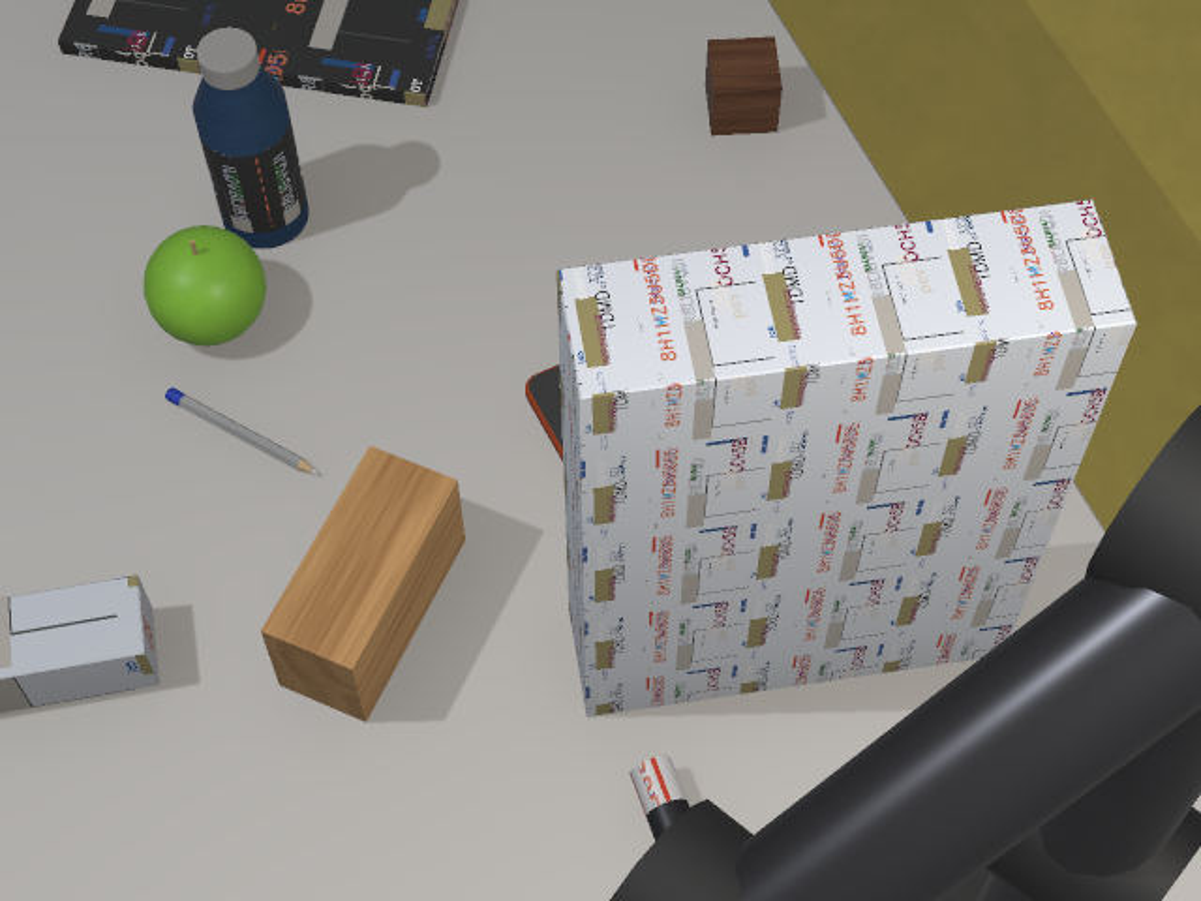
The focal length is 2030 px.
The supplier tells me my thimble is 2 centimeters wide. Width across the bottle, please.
4.8 centimeters.
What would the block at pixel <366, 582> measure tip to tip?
12.5 centimeters.
